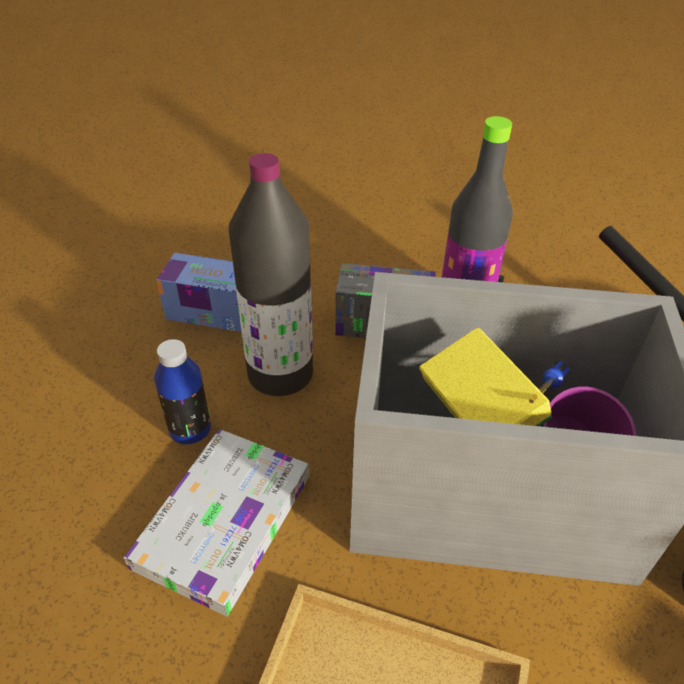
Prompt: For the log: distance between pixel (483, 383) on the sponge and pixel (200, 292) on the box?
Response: In the real scene, pixel (483, 383) on the sponge and pixel (200, 292) on the box are separated by 17.5 in, point to point.

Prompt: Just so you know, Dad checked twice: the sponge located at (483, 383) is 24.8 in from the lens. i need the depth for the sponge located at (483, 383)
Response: Seen from the camera, the sponge located at (483, 383) lies at a depth of 24.8 in.

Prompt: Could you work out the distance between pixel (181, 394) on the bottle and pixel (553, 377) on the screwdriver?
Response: From pixel (181, 394) on the bottle to pixel (553, 377) on the screwdriver it is 15.7 in.

